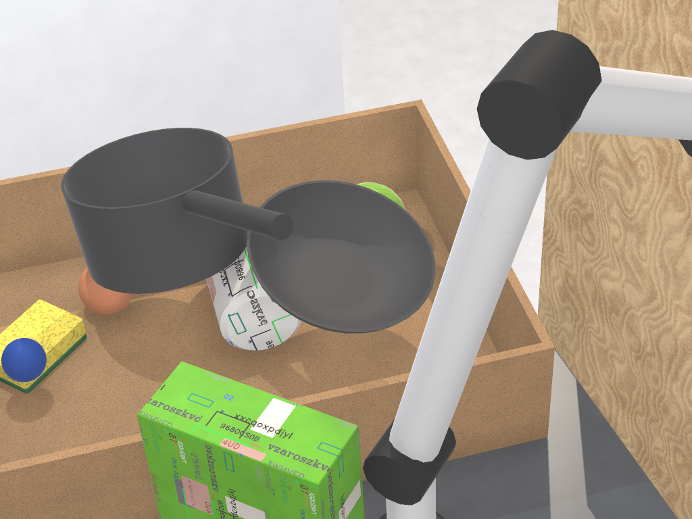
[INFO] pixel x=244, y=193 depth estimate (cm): 149.4
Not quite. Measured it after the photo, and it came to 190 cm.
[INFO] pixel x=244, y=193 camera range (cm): 190
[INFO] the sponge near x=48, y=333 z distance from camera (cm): 173.1
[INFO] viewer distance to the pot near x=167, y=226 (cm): 159.8
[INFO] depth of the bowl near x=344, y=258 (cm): 174.1
